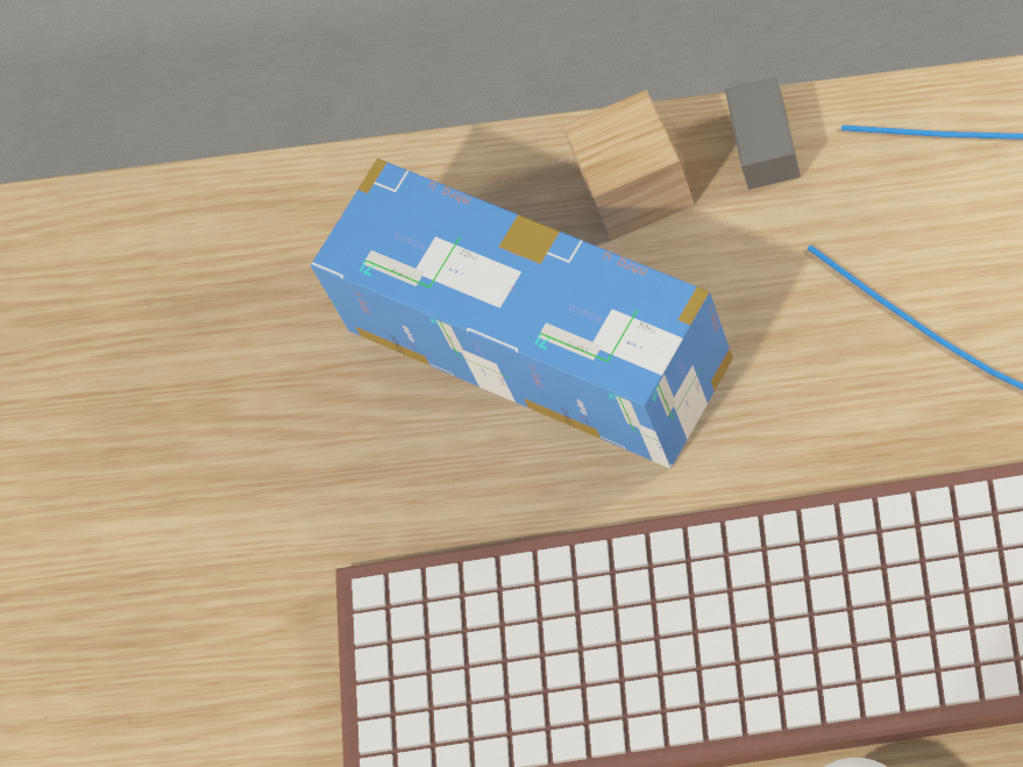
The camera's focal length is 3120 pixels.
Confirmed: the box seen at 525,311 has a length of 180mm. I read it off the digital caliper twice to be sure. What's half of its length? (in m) 0.09 metres
